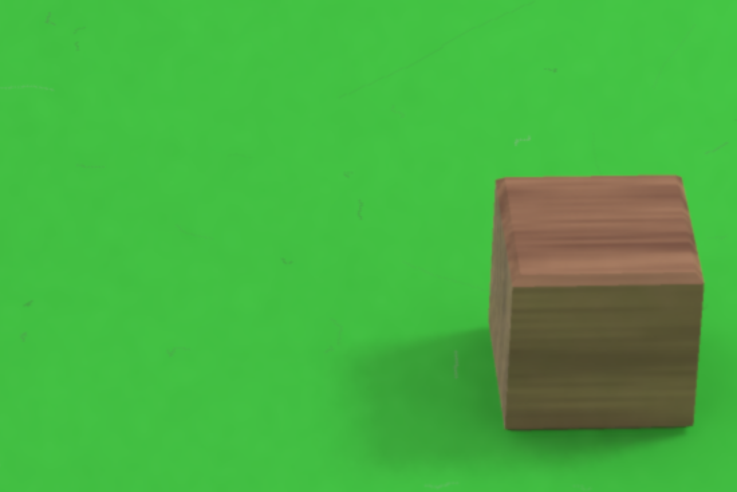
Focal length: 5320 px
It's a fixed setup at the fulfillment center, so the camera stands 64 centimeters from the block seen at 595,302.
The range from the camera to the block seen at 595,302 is 64 centimeters.
